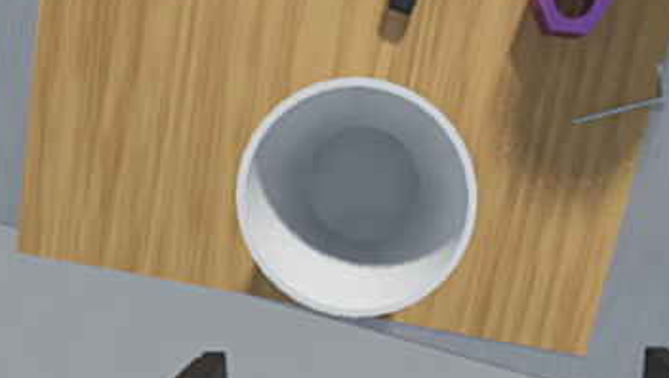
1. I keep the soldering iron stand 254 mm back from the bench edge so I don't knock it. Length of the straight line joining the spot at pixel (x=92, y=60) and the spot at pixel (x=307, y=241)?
Between the spot at pixel (x=92, y=60) and the spot at pixel (x=307, y=241), the distance is 141 mm.
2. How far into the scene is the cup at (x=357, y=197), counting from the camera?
The depth at the cup at (x=357, y=197) is 302 mm.
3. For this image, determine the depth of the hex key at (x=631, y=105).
The hex key at (x=631, y=105) has a depth from the camera of 288 mm.
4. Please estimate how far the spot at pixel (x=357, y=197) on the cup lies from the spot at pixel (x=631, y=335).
The straight-line distance between the spot at pixel (x=357, y=197) on the cup and the spot at pixel (x=631, y=335) is 172 mm.
